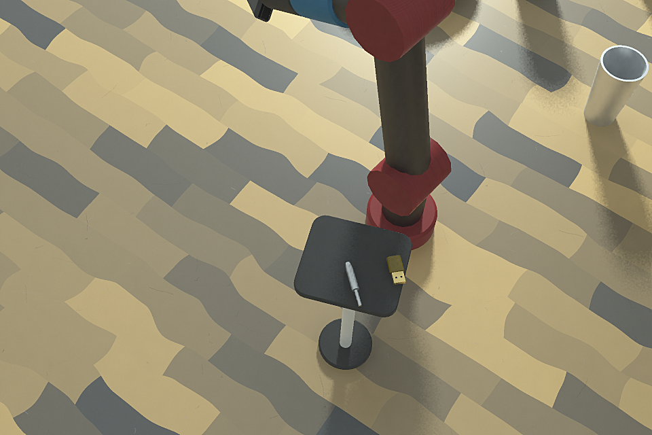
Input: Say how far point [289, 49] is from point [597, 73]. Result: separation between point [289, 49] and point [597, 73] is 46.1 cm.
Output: 46.1 cm
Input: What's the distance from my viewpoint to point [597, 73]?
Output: That's 114.3 cm.
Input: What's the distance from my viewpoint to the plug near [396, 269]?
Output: The camera is 82.4 cm from the plug near [396, 269].
